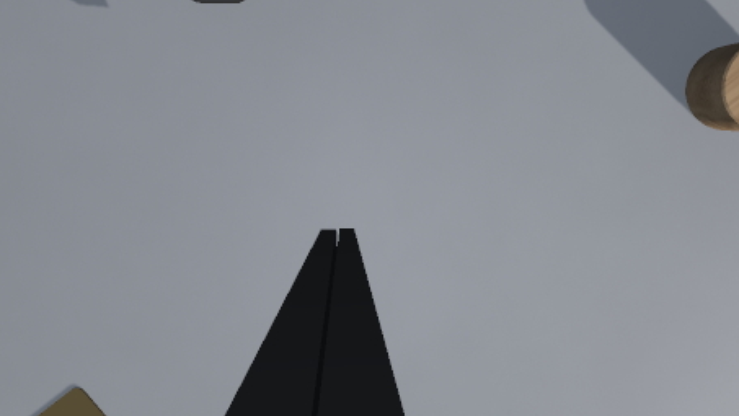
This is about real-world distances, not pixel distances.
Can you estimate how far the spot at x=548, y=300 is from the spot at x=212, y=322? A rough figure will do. ~0.12 m
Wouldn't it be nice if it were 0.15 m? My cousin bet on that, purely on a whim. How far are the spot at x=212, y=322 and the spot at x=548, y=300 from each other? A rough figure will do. ~0.12 m
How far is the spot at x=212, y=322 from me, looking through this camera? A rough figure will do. ~0.21 m
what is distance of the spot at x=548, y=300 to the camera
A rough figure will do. ~0.2 m
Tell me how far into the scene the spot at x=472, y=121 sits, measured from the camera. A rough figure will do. ~0.19 m
